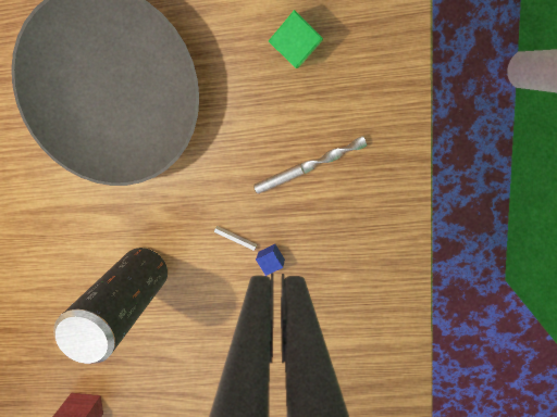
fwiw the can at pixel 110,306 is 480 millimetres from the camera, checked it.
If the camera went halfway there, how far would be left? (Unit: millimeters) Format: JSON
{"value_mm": 240}
